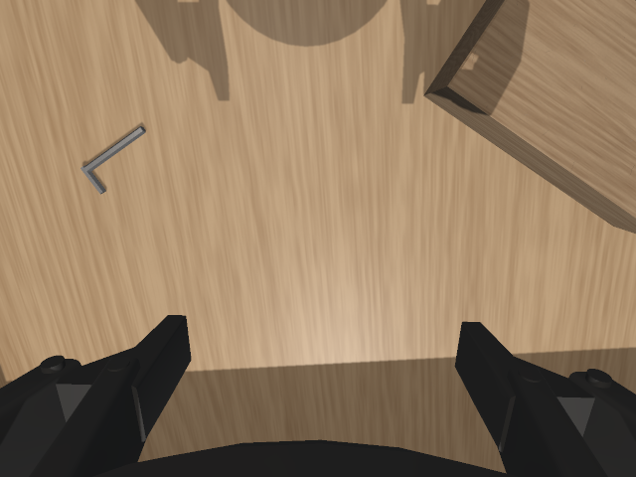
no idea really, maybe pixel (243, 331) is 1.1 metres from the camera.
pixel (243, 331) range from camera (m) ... 0.22
